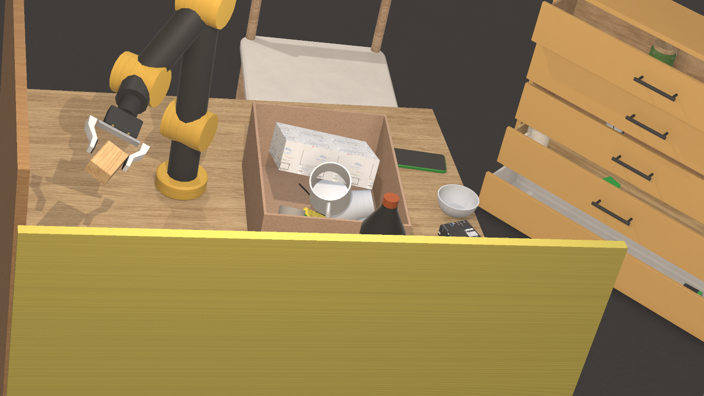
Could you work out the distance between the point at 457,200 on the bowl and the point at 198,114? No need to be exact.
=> They're about 0.6 metres apart.
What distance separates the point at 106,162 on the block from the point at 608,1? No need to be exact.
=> Straight line: 2 metres.
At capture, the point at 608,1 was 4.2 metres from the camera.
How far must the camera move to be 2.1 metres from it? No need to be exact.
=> It works out to 2.1 metres.
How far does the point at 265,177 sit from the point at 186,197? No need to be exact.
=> Straight line: 0.2 metres.
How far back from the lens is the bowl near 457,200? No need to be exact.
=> The camera is 3.3 metres from the bowl near 457,200.
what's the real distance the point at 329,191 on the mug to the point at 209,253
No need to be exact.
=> Straight line: 0.7 metres.
